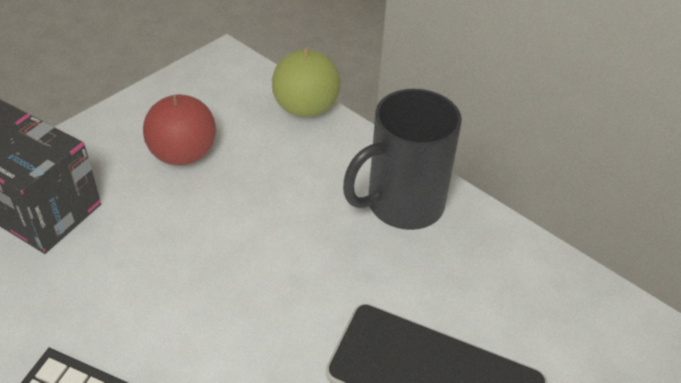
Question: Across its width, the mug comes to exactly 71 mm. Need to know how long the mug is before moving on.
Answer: 119 mm

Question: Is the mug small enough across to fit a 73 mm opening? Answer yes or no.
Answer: yes

